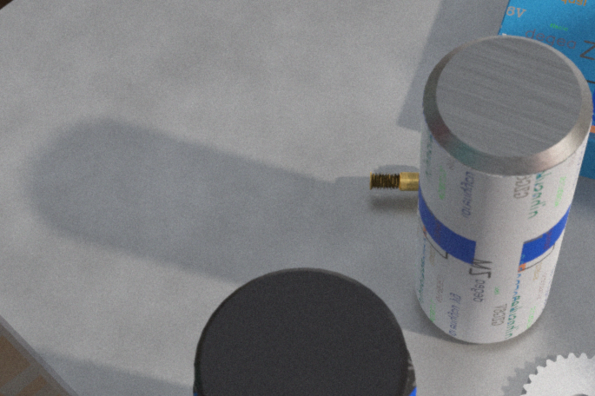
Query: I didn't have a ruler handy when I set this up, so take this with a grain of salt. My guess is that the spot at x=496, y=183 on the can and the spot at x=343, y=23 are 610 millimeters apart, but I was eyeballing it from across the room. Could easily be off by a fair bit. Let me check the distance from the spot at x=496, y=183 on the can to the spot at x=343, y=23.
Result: 209 millimeters
